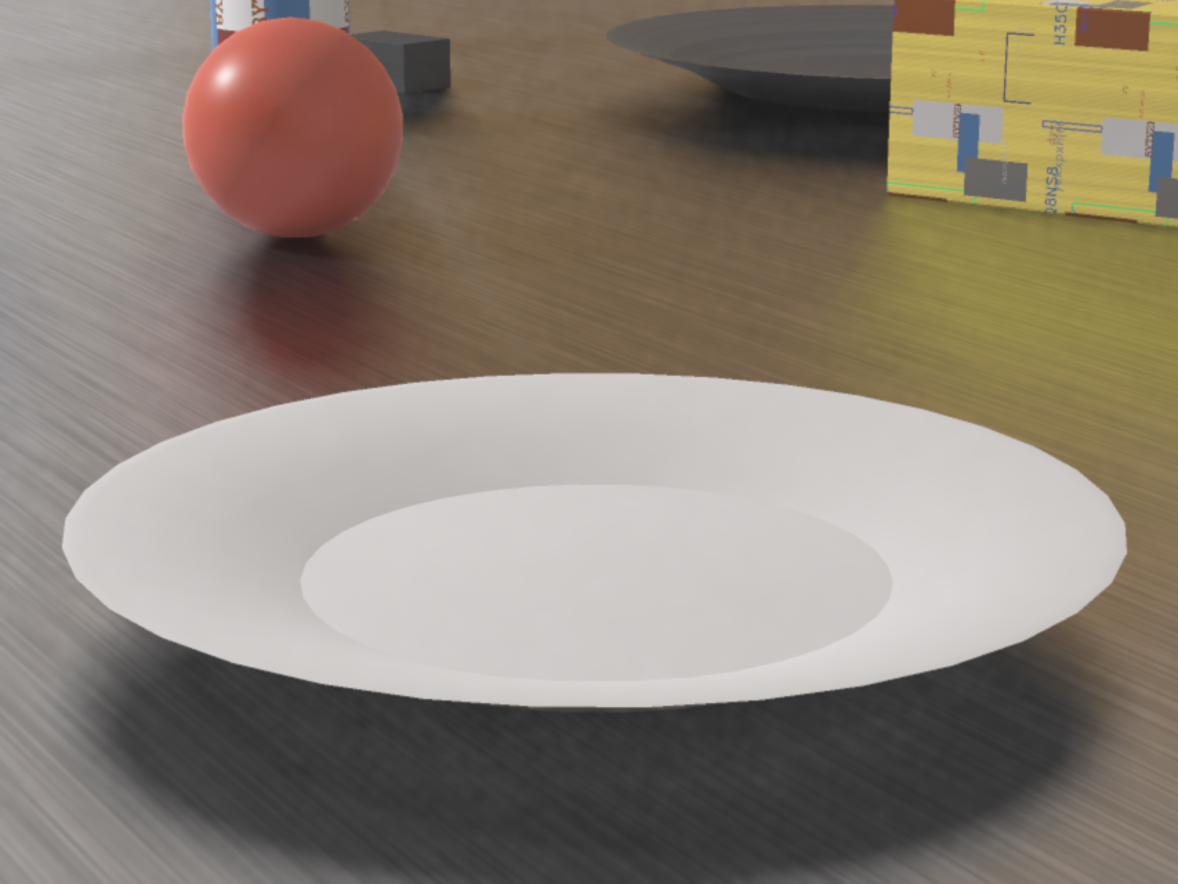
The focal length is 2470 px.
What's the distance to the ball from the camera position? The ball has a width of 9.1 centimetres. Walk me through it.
True size = 9.1 cm (as stated)
Edges: (182, 127), (402, 127)
Size in the image = 402 − 182 = 220 px
Distance from the camera = focal length × true size / size in the image = 2470 × 9.1 / 220 = 102.2 cm
